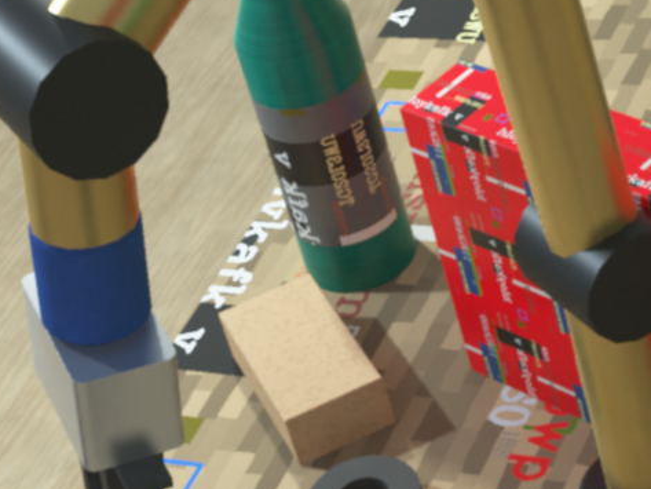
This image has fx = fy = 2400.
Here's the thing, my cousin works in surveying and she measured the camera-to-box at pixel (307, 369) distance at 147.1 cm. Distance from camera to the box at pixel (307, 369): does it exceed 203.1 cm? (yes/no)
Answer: No
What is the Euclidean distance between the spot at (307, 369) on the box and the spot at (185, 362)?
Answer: 12.6 cm
